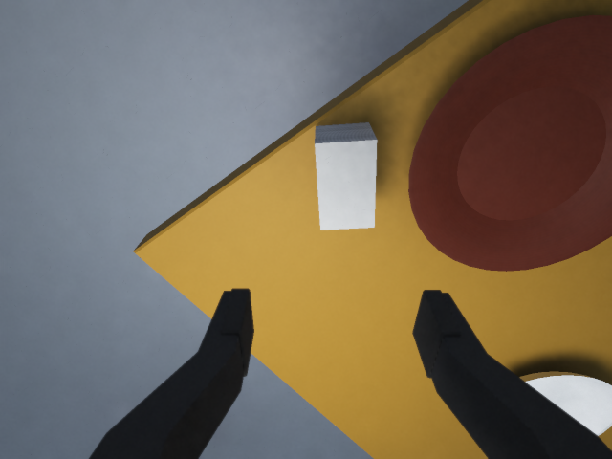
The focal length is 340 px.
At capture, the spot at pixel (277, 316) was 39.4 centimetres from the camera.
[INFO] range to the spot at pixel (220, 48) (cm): 119.7
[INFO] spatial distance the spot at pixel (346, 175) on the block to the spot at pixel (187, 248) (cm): 18.9
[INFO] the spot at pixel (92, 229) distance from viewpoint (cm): 161.5
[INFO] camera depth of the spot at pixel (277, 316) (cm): 39.4
